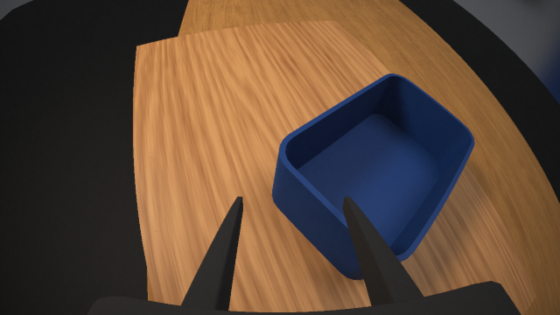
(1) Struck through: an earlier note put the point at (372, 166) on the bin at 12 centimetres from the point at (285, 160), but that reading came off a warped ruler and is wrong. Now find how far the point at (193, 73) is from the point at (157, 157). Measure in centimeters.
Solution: 12.3 cm
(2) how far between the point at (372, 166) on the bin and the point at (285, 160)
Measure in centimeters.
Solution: 11 cm
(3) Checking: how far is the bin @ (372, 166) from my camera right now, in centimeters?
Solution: 23.2 cm
